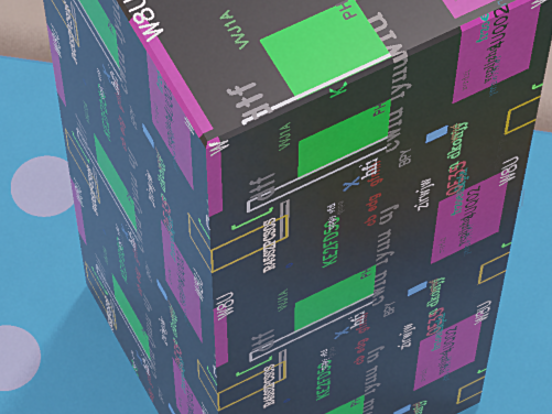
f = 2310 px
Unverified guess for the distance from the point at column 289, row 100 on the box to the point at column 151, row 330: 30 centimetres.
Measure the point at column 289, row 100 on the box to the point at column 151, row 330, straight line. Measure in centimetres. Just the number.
13.8
